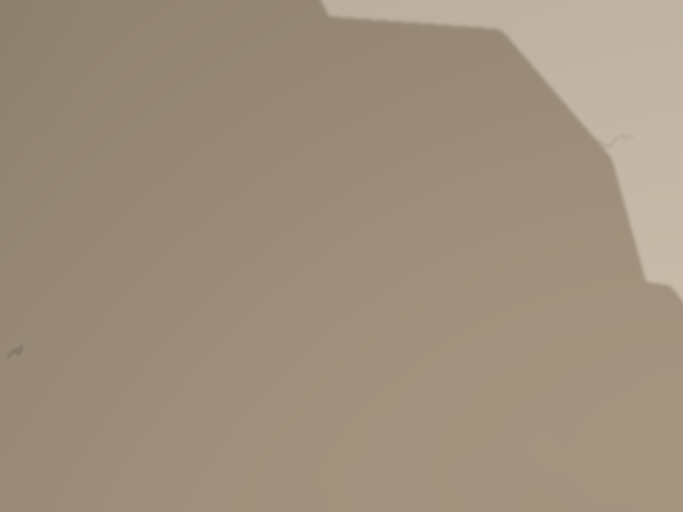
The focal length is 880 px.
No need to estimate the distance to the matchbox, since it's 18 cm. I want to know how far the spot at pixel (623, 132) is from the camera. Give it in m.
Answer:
0.103 meters
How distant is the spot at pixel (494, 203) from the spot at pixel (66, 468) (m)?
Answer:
0.058 meters
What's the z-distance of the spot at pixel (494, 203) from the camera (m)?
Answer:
0.104 meters
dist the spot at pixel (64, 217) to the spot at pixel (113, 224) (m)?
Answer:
0.008 meters
